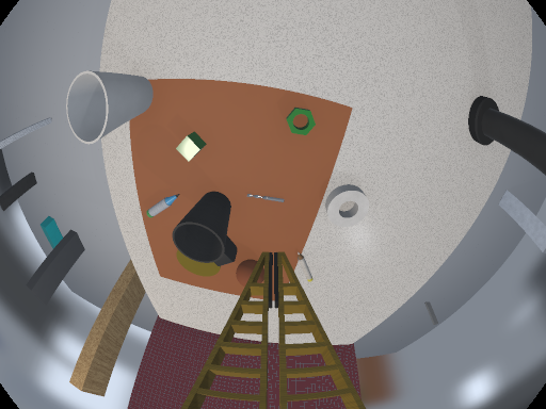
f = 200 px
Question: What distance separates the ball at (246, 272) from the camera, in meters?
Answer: Approximately 0.352 m.

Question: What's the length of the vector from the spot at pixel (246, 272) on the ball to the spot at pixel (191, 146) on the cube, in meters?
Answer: Approximately 0.234 m.

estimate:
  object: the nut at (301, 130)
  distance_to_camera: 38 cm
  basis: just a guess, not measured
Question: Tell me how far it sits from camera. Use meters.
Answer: Approximately 0.24 m.

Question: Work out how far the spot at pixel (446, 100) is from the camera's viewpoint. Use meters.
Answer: Approximately 0.203 m.

